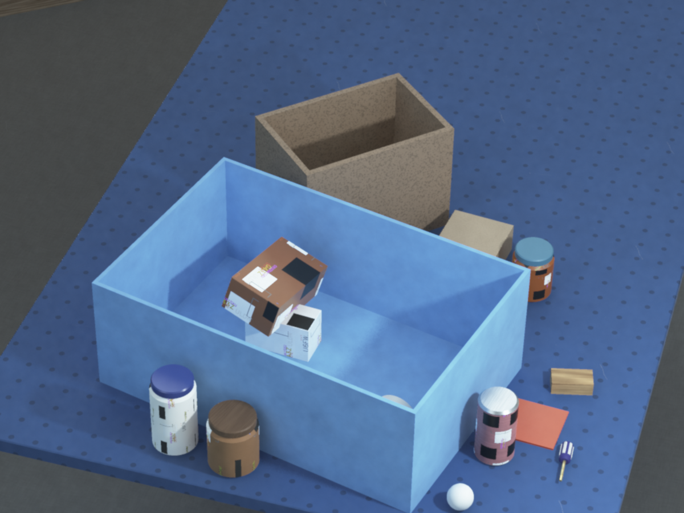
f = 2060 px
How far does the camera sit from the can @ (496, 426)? 10.8 feet
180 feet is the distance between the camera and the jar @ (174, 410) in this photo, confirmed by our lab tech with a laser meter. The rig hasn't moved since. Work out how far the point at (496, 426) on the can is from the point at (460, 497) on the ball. 0.4 feet
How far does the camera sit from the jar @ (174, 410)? That 180 feet doesn't fit this picture. I'd estimate 10.8 feet.
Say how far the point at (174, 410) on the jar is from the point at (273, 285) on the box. 1 foot
